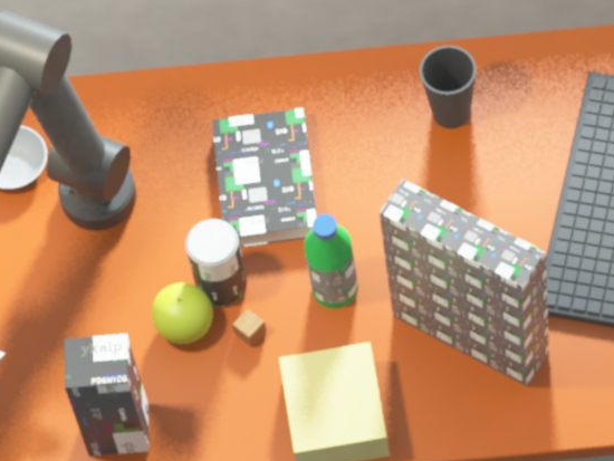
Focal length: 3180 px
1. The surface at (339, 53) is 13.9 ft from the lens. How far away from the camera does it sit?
13.9 ft
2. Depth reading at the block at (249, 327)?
13.2 ft
